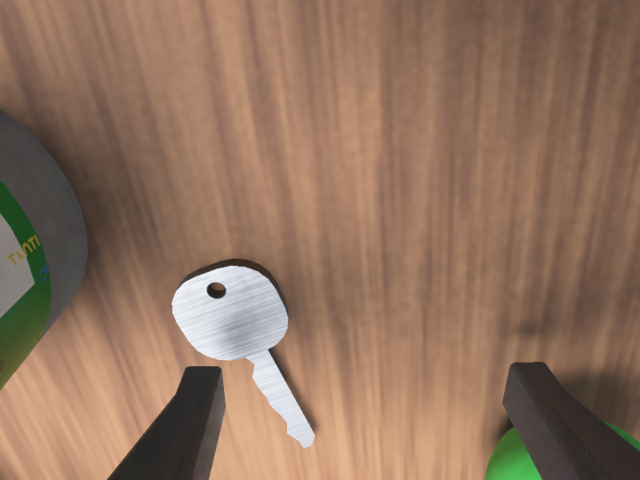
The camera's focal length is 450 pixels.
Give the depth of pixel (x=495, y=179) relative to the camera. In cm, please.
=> 8.7 cm
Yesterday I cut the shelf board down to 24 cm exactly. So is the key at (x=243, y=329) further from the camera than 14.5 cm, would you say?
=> No
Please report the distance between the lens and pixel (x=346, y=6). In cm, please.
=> 7.3 cm
